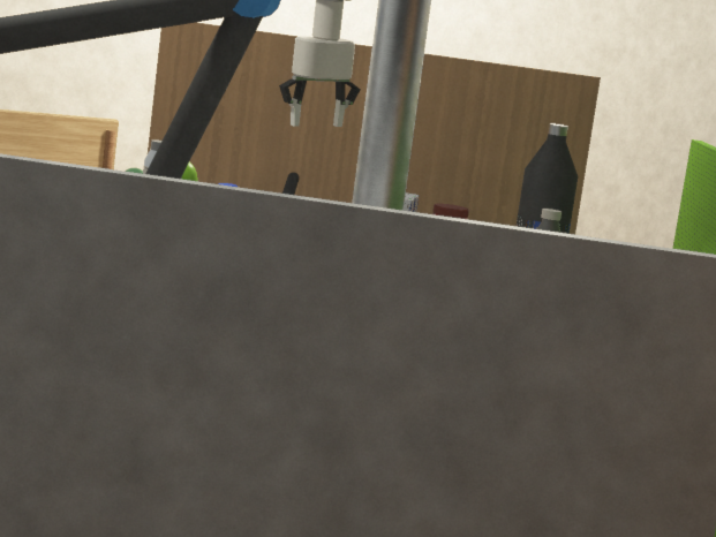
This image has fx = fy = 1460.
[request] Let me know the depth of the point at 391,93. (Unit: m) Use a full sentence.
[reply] The z-distance from the camera to the point at 391,93 is 1.83 m.
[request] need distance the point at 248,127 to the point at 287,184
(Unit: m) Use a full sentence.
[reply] Taking depth into account, the point at 248,127 and the point at 287,184 are 0.25 m apart.
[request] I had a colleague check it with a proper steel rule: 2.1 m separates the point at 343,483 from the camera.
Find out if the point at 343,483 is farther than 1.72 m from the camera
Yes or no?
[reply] yes
